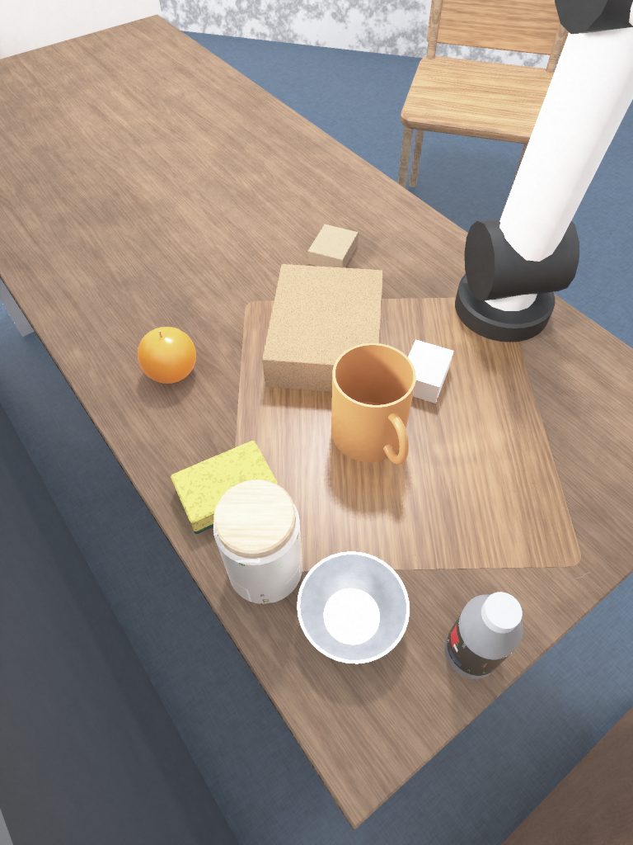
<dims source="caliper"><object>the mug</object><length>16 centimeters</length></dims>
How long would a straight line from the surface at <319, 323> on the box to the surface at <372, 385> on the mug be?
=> ~12.9 centimeters.
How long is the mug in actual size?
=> 16 centimeters.
